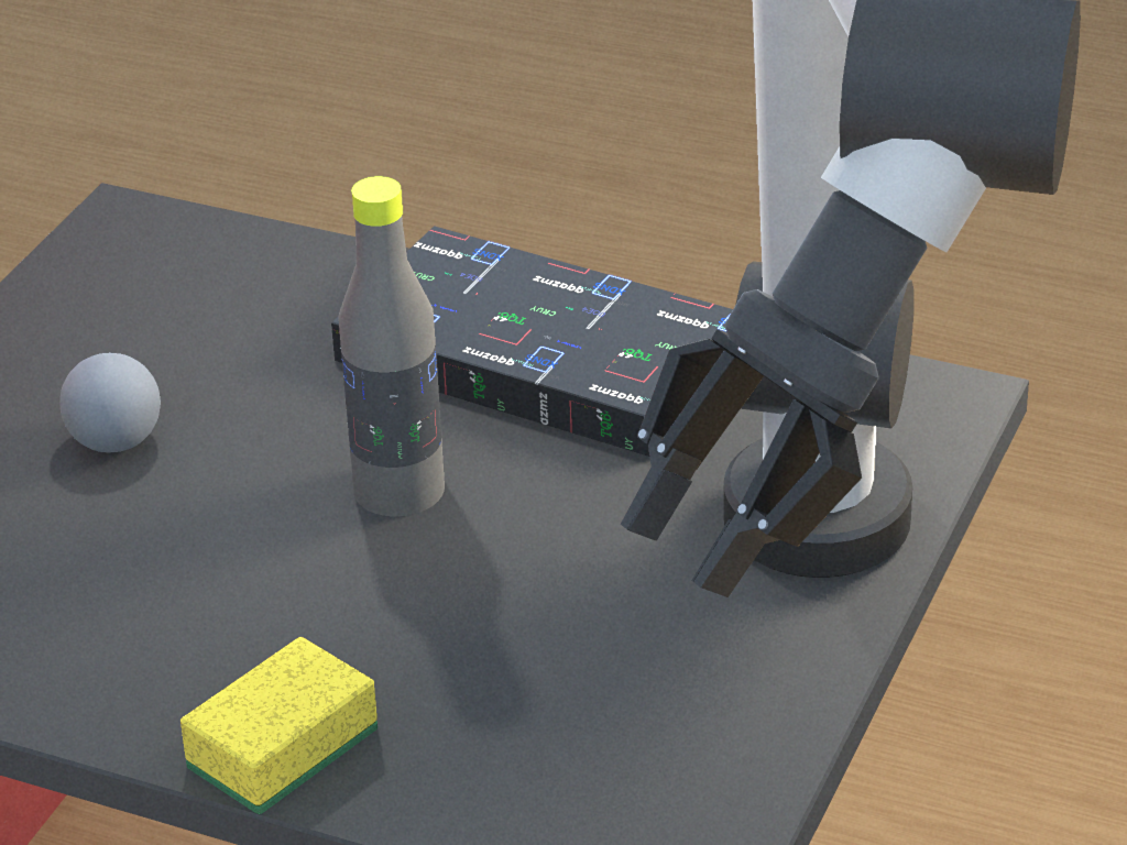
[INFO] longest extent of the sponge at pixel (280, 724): 0.11m
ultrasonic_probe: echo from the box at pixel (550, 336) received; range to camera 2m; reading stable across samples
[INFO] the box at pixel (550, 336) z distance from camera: 2m
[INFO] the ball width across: 0.06m
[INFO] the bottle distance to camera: 1.83m
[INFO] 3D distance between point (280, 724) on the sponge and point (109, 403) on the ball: 0.33m
